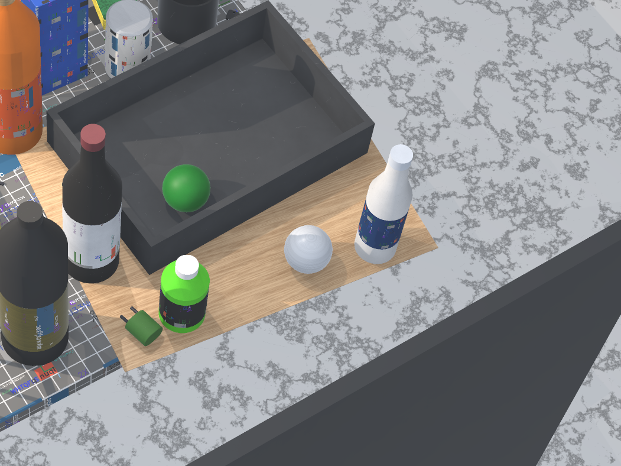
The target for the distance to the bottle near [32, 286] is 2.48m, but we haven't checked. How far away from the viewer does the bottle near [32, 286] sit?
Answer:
roughly 2.07m
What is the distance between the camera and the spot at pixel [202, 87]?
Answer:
roughly 2.51m
